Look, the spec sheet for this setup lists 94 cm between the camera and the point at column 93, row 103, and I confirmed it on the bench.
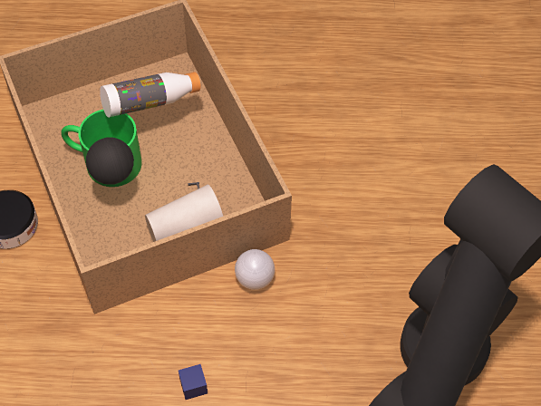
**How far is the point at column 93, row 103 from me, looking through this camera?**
94 cm.

